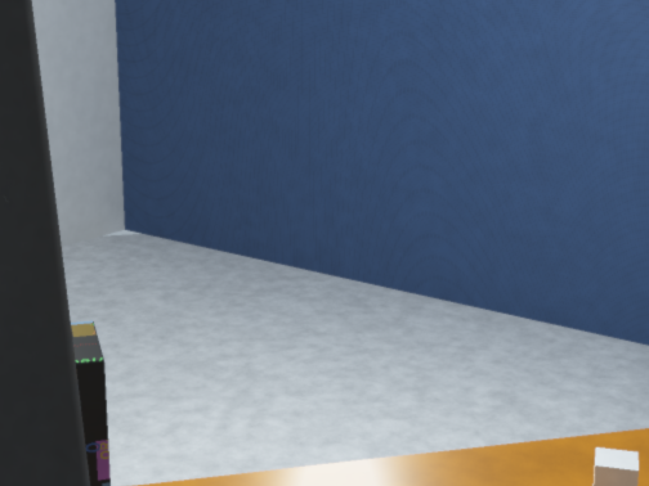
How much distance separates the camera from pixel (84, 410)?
approximately 560 mm
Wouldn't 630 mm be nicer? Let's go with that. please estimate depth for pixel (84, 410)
approximately 560 mm
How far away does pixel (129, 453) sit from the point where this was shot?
approximately 2895 mm
